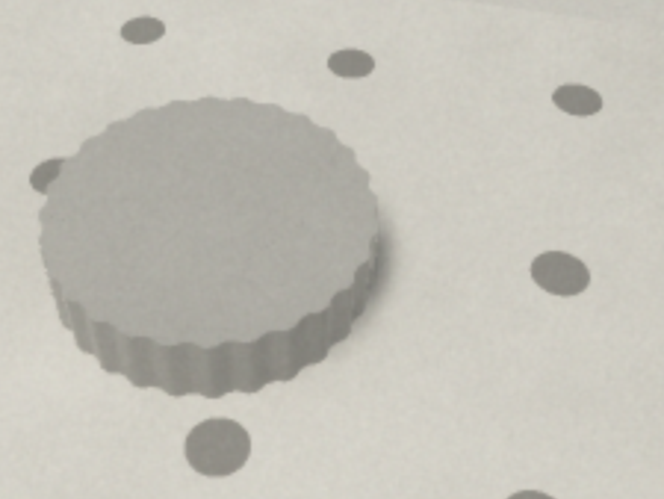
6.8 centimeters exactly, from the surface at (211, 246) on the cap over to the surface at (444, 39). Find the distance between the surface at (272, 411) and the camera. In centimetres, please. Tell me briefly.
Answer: The surface at (272, 411) sits 12.3 centimeters from the camera.
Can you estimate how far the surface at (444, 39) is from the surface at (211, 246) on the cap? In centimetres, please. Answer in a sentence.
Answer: The vector from the surface at (211, 246) on the cap to the surface at (444, 39) has a length of 6.8 centimeters.
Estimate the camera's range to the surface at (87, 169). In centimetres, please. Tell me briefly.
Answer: The depth of the surface at (87, 169) is 13.4 centimeters.
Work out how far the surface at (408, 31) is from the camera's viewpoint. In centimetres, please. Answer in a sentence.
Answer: Measured from the camera, the surface at (408, 31) is 17.3 centimeters away.
